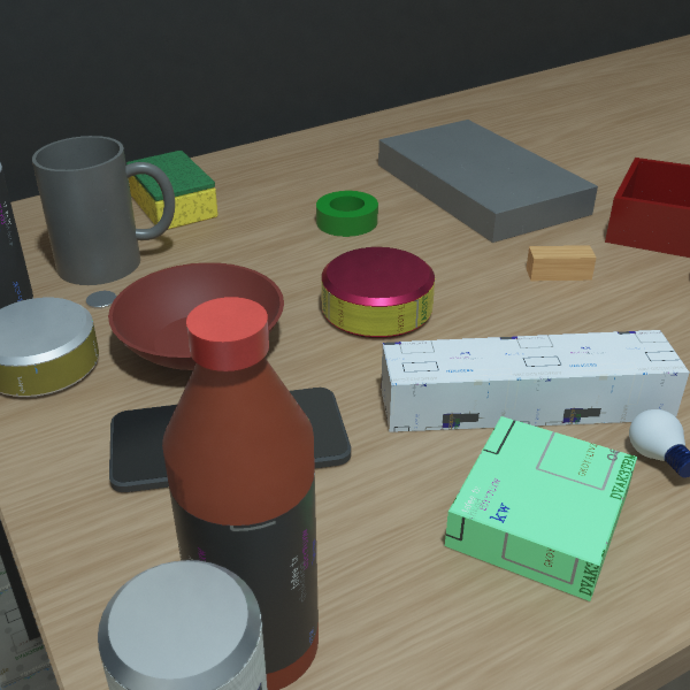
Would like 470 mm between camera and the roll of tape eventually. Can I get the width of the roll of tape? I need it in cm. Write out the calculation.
Distance from the camera ≈ 75.7 cm
Endpoints: (316, 213), (377, 213)
Apparent span = 377 - 316 = 61 px
Focal length ≈ 840 px
Real span = distance from the camera * apparent span / focal length = 75.7 * 61 / 840 = 5.5 cm
